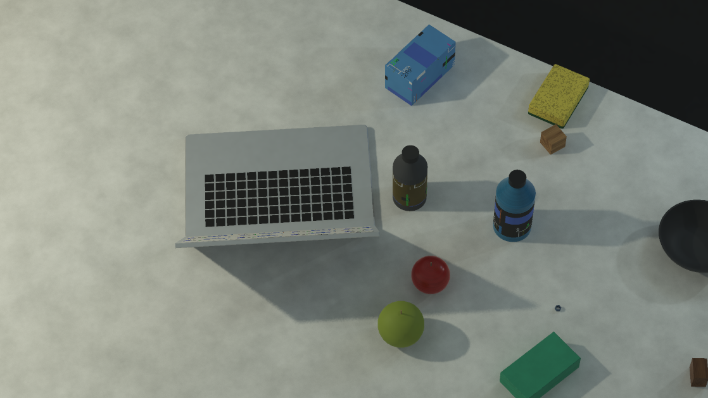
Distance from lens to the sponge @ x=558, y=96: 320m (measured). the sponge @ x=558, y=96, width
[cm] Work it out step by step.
320m can't be right, so I'll go by the picture.
Depth ≈ 315.1 cm
Edges: (541, 85), (576, 106)
Apparent span = √((576 − 541)² + (106 − 85)²) = 41 px
Focal length ≈ 1710 px
True span = depth × apparent span / focal length = 315.1 × 41 / 1710 = 7.6 cm
